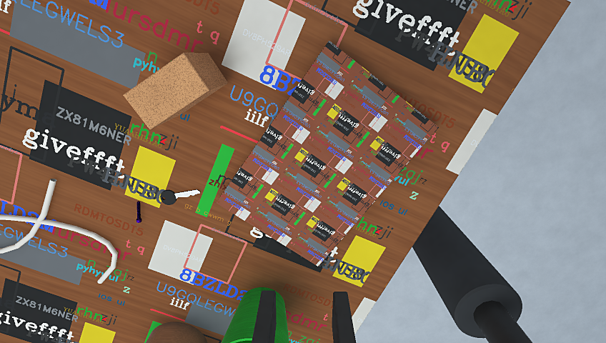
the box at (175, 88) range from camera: 29 centimetres.
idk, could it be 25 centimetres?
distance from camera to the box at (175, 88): 29 centimetres.
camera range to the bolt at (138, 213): 42 centimetres.
